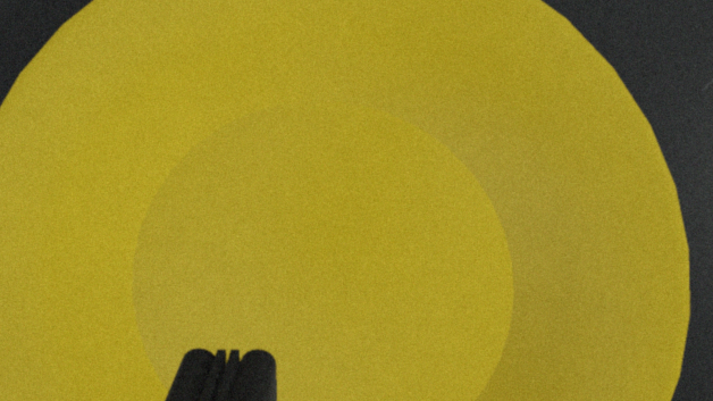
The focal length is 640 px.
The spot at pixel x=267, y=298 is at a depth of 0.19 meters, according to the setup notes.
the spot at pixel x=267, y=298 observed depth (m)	0.19
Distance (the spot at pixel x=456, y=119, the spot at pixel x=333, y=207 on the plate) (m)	0.04
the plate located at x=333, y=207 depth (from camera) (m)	0.19
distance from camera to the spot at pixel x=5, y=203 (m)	0.17
